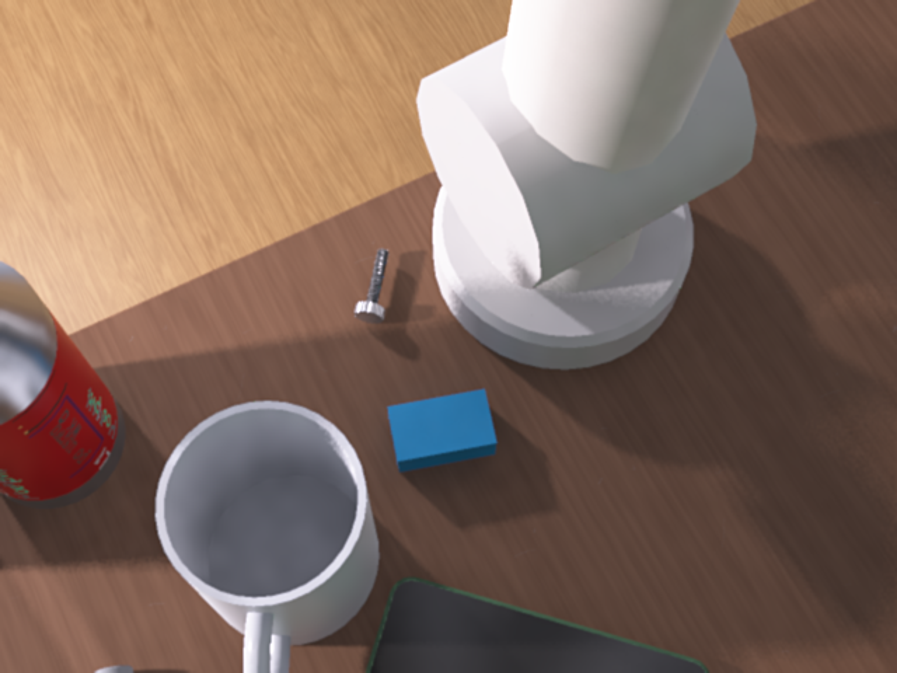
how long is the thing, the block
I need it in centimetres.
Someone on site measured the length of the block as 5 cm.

5

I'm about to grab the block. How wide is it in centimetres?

3

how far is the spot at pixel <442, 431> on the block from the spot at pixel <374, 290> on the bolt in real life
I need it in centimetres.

9

